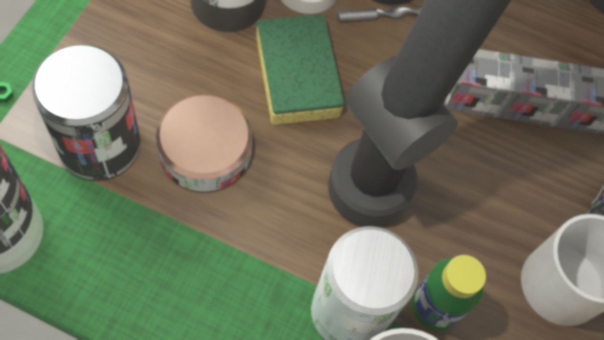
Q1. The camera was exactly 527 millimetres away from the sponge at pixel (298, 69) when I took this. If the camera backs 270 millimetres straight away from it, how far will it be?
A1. That comes to 797 millimetres.

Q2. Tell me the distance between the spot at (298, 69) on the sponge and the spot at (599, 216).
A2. It comes to 216 millimetres.

